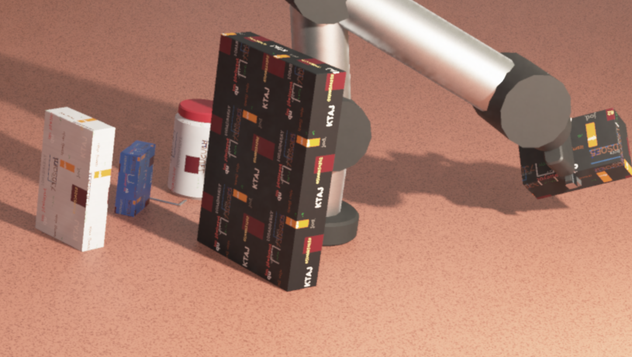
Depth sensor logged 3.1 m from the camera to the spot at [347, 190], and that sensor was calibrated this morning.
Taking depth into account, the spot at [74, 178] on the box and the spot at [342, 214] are 0.45 m apart.
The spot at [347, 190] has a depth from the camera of 3.1 m.
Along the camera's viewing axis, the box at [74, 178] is 2.65 m out.
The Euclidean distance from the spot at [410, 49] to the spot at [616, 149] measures 0.43 m.
